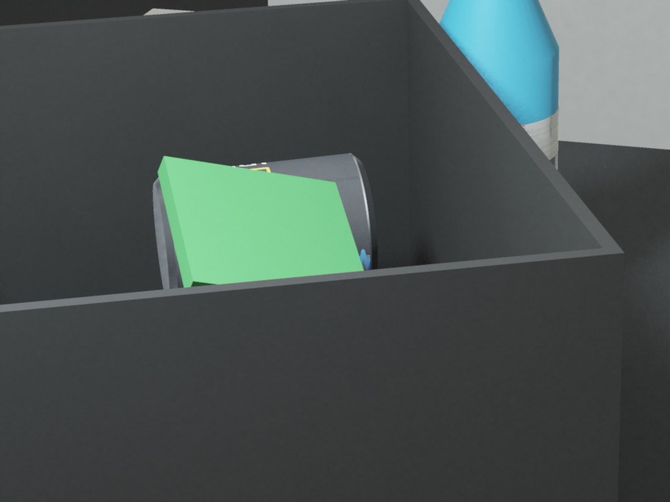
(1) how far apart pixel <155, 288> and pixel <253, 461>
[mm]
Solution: About 403 mm.
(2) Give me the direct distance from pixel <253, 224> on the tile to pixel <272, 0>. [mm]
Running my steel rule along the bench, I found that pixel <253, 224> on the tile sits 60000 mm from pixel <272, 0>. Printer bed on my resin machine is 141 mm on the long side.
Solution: About 1600 mm, going by the photo. Is 60000 mm a typo?
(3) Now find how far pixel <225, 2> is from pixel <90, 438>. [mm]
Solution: About 4322 mm.
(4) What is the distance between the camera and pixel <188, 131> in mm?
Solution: About 1226 mm.
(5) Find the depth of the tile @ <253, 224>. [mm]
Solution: About 989 mm.
